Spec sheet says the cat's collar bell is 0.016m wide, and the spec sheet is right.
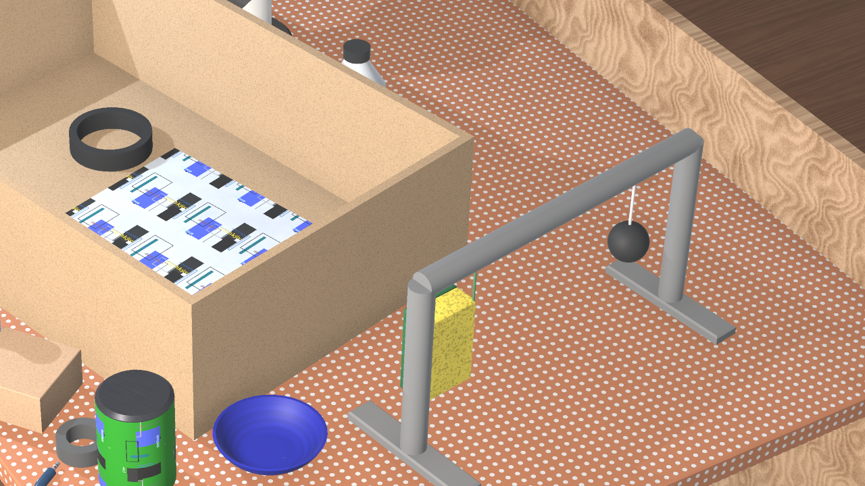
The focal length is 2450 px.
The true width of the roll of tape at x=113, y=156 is 0.09m.
